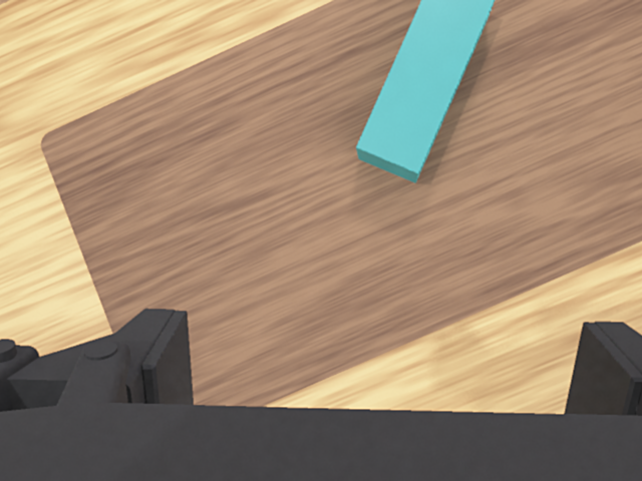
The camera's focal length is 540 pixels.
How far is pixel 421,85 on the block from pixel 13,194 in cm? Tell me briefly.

Somewhere around 32.1cm.

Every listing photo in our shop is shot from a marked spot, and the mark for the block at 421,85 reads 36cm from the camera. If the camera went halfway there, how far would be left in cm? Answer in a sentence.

That would be 18cm.

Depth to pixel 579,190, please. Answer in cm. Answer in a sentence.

The camera is 37.7cm from pixel 579,190.

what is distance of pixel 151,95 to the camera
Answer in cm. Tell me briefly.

Depth: 42.2cm.

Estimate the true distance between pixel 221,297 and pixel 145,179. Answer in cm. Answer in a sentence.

It comes to 10.7cm.

